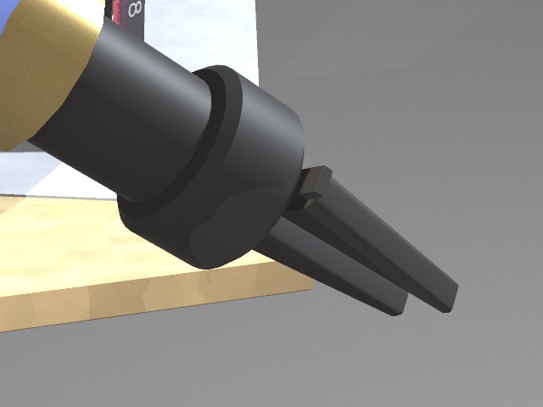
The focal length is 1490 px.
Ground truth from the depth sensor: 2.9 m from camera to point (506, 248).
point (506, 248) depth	2.9 m
